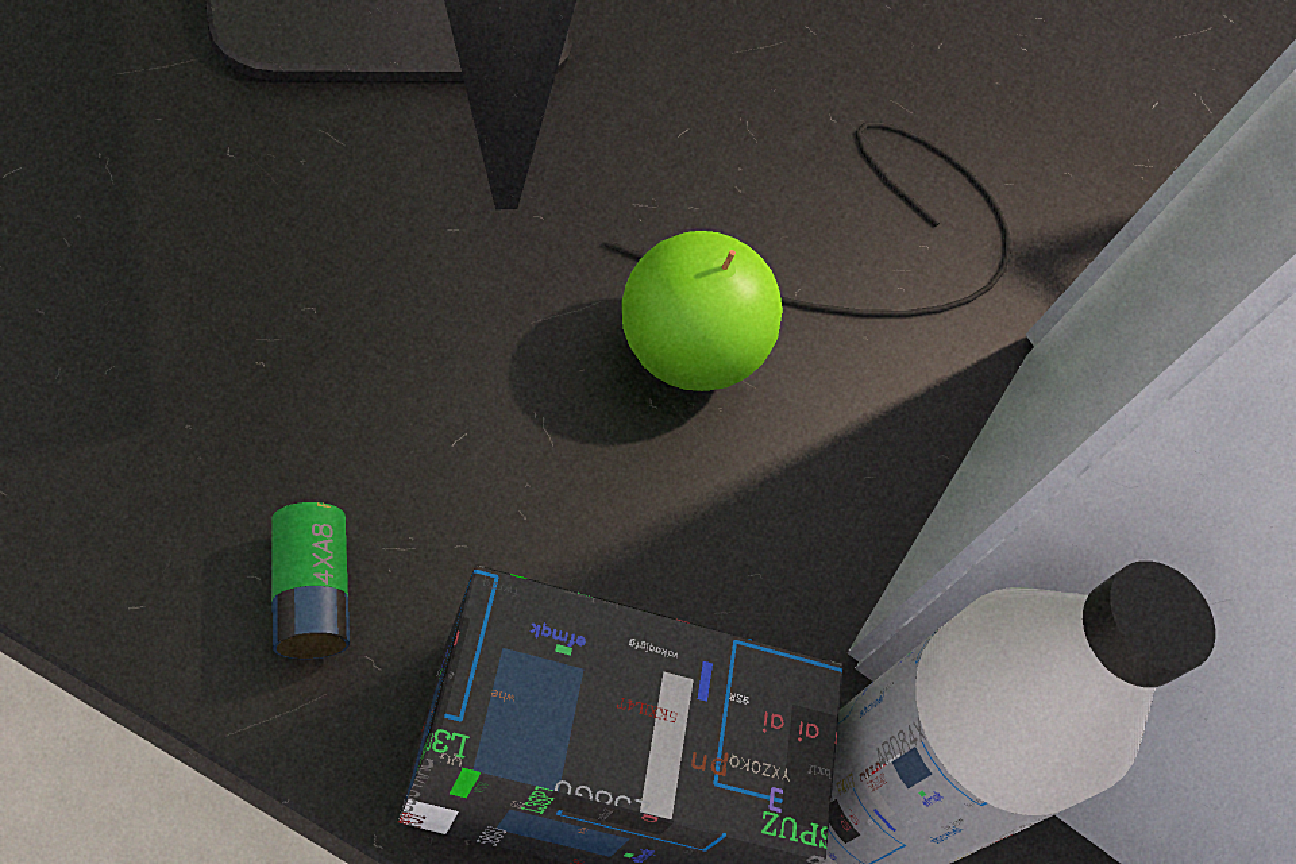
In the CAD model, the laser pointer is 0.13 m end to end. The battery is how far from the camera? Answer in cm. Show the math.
True size ≈ 5.4 cm
Endpoints: (309, 502), (311, 657)
Size in the image = √((311 - 309)² + (657 - 502)²) = 155 px
Focal length ≈ 1300 px
Depth = focal length · true size / size in the image = 1300 · 5.4 / 155 = 45.3 cm
